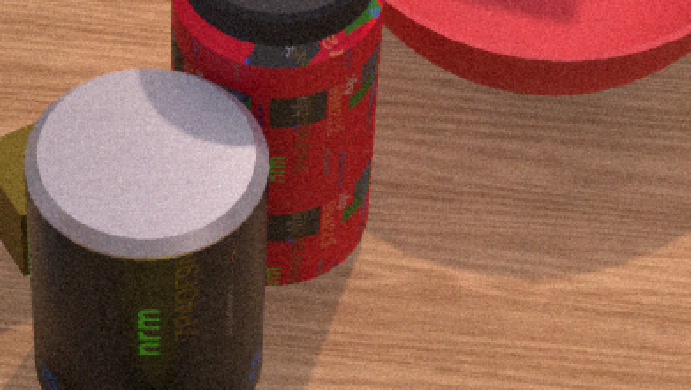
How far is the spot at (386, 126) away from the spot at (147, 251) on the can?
0.192 meters
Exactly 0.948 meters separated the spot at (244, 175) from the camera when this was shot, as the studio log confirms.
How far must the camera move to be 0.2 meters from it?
0.748 meters
